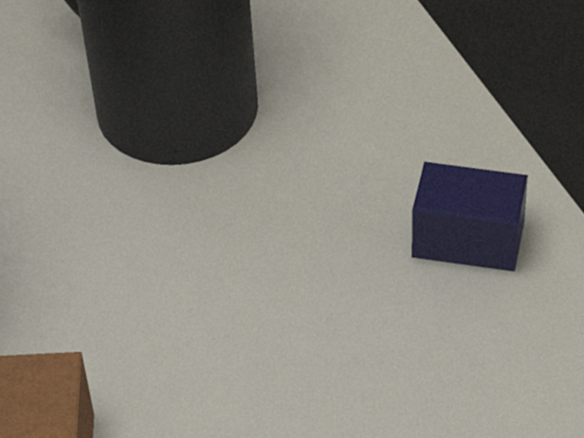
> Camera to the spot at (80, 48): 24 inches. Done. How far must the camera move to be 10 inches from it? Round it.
Going by the figure you gave, it's 14 inches.
